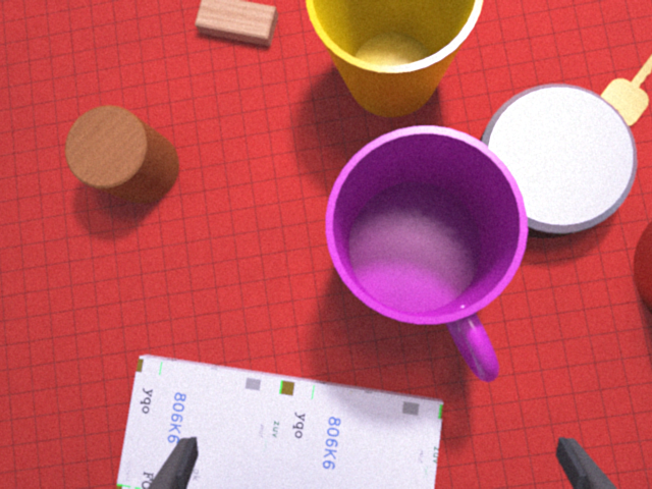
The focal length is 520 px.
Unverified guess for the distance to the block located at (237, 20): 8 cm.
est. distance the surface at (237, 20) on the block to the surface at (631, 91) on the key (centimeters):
24.9
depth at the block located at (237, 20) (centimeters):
33.9
